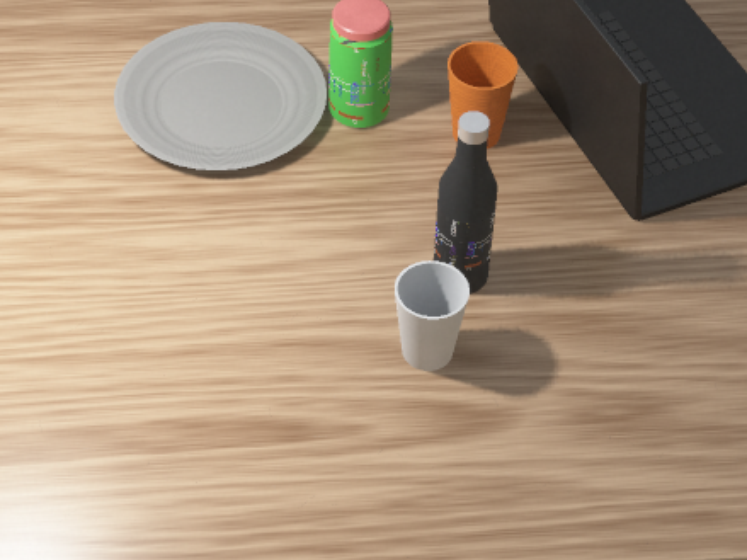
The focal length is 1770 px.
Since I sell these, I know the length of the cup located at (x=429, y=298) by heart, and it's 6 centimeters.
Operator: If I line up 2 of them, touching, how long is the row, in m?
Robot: 0.12 m
